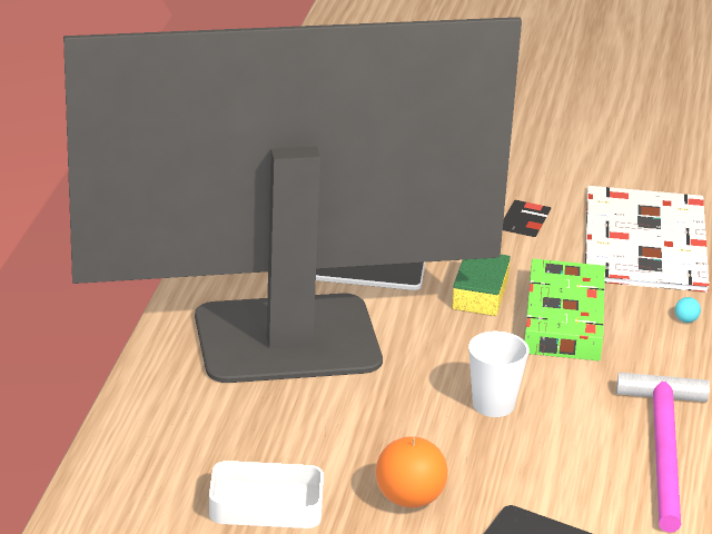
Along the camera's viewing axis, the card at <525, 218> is 2.9 m out.
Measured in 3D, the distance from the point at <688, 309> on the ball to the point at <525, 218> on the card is 0.3 m.
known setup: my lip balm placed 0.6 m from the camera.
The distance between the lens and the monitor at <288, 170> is 2.5 m.
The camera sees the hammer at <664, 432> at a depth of 2.5 m.
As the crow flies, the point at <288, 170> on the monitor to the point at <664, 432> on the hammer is 0.5 m.
